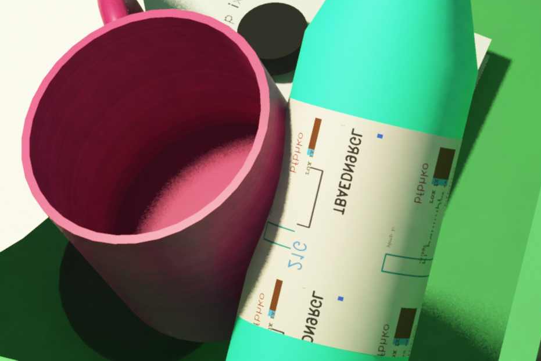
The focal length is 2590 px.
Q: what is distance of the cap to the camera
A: 41.3 in
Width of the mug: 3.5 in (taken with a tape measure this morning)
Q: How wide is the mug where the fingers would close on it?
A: 3.5 in
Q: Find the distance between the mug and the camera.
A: 36.9 in
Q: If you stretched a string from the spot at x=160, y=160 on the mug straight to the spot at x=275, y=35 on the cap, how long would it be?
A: 4.8 in
